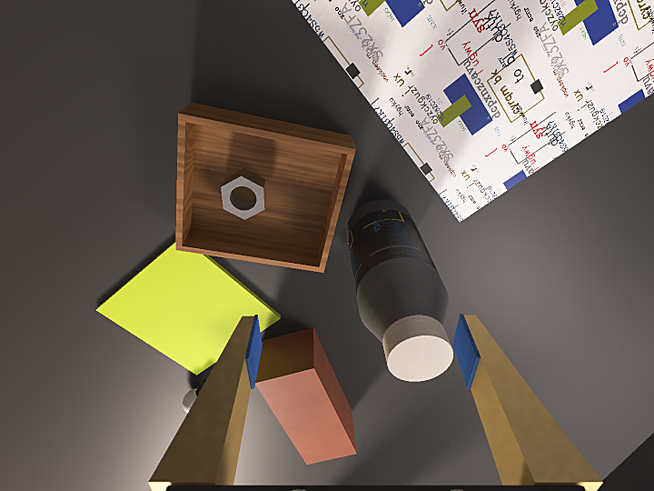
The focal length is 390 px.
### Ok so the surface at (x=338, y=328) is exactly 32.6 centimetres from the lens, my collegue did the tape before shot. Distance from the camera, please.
32.6 centimetres

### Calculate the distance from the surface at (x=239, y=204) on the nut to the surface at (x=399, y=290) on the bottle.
Approximately 12 centimetres

